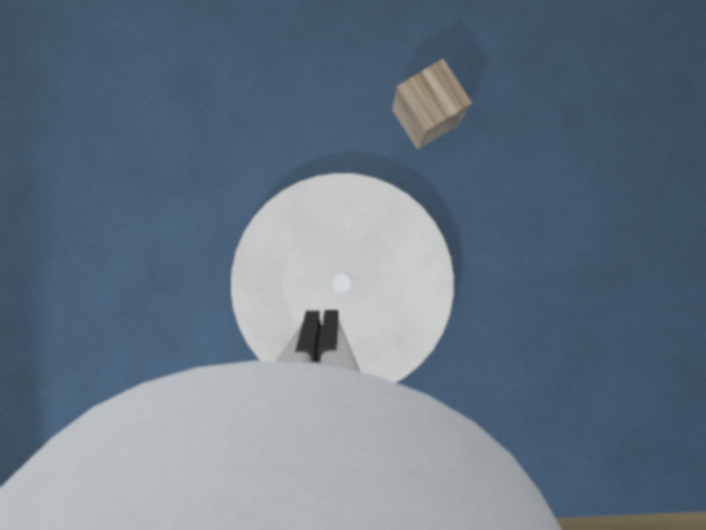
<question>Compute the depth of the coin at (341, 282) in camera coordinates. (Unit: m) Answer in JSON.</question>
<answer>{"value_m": 0.399}</answer>
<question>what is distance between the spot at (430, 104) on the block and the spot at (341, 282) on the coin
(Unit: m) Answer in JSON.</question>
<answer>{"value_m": 0.18}</answer>
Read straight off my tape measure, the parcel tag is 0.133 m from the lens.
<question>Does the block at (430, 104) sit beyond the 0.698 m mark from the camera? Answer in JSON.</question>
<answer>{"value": false}</answer>
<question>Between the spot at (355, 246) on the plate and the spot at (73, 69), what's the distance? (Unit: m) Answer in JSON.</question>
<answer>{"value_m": 0.335}</answer>
